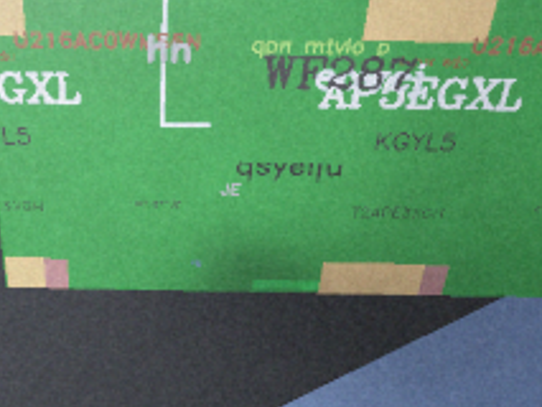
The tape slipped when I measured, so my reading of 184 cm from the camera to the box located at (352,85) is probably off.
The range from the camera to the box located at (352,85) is 17 cm.
